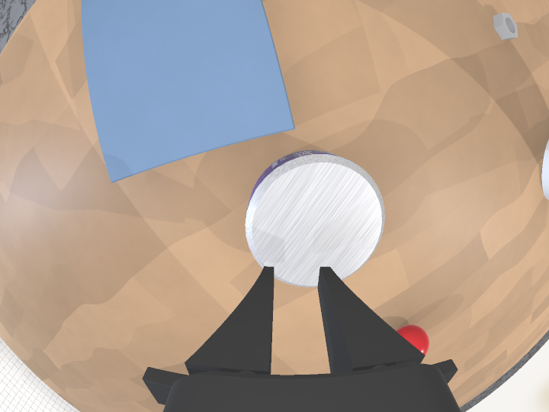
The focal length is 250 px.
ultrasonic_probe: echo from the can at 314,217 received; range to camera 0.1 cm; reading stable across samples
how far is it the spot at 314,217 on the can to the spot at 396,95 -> 10.6 cm
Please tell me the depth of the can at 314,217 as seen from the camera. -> That 0.1 cm doesn't fit this picture. I'd estimate 13.6 cm.
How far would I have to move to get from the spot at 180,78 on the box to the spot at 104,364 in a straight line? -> 35.1 cm
